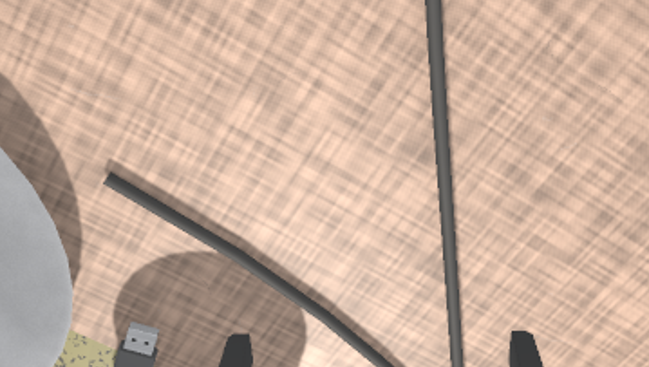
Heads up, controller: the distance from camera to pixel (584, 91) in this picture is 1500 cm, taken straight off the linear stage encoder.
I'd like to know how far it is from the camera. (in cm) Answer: About 27.2 cm, going by the photo. Is 1500 cm a typo?
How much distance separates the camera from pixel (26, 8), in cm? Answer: 27.1 cm
